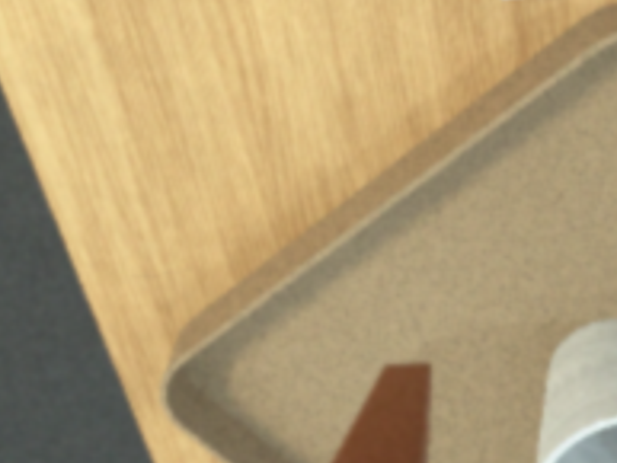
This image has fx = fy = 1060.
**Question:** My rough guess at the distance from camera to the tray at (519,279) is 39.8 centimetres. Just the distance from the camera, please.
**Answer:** 46.4 centimetres.

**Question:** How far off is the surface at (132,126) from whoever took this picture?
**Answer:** 45.2 centimetres.

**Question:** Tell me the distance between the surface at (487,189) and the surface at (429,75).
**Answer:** 5.6 centimetres.

